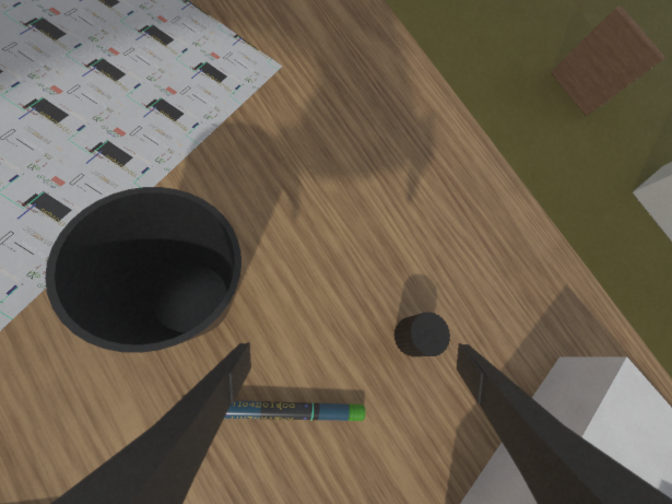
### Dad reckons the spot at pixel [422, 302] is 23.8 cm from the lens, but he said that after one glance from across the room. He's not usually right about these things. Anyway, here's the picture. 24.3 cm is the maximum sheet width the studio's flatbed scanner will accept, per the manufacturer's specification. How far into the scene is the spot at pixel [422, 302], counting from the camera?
25.4 cm

